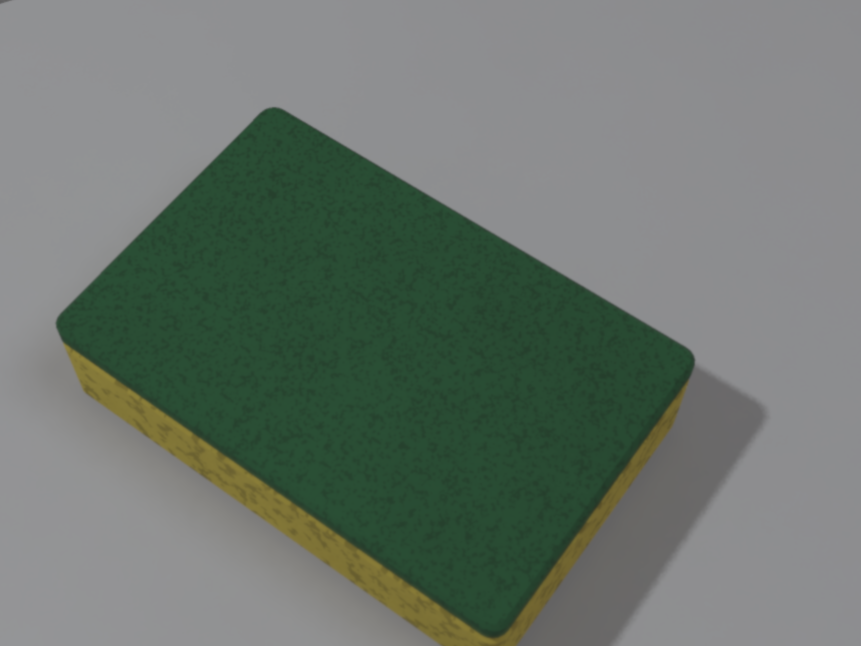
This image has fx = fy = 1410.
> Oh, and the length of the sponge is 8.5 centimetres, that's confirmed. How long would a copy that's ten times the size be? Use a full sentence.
Going by the figure you gave, it's 85 centimetres.
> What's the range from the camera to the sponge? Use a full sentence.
The sponge sits 21 centimetres from the camera.
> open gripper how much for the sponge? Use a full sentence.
The span of the sponge from edge to edge is 5.7 centimetres.
